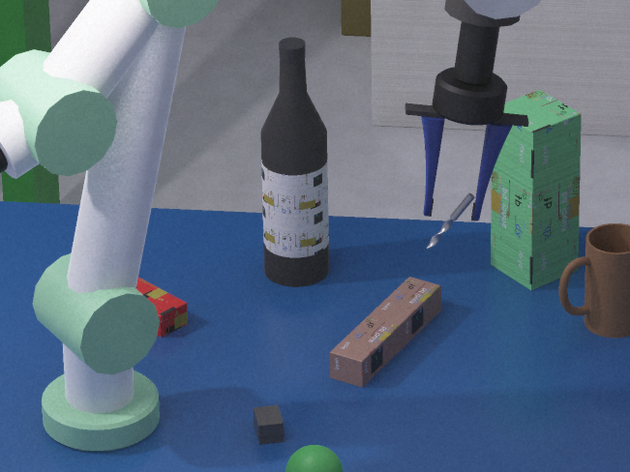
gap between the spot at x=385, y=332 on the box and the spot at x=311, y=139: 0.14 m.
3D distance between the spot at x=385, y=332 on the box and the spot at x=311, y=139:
0.14 m
